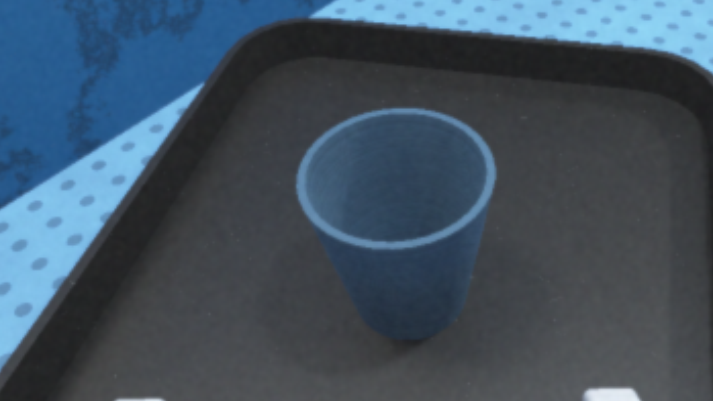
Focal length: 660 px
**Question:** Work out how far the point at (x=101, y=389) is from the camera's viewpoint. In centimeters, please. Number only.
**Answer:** 28.7

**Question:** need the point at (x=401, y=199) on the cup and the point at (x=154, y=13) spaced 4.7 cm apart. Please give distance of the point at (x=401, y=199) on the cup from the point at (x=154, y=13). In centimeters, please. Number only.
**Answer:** 54.6

